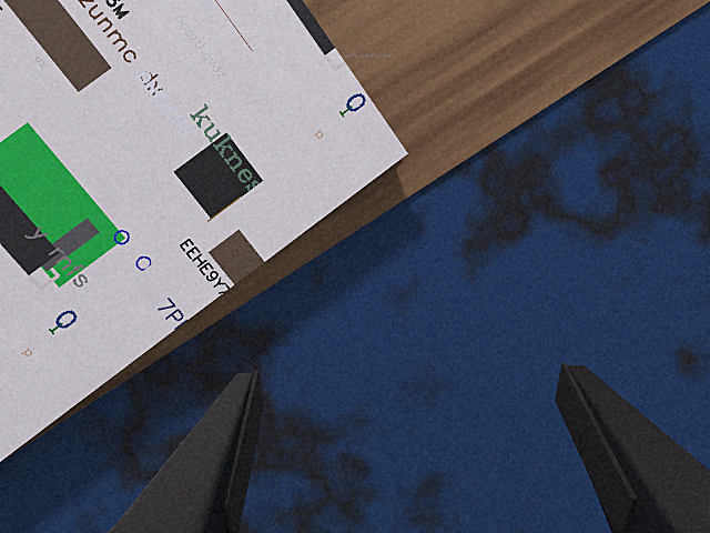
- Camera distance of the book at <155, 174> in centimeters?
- 14.4 cm.
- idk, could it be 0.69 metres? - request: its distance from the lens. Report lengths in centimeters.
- 14.4 cm.
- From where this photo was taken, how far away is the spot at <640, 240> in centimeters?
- 17.9 cm.
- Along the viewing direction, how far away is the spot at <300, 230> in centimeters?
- 15.1 cm.
